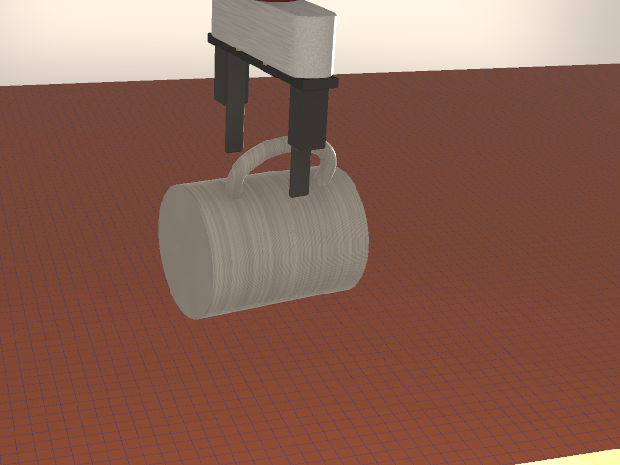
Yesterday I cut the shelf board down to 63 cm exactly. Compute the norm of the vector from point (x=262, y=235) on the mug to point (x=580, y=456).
52.9 cm

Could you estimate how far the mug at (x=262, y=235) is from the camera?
66.7 cm

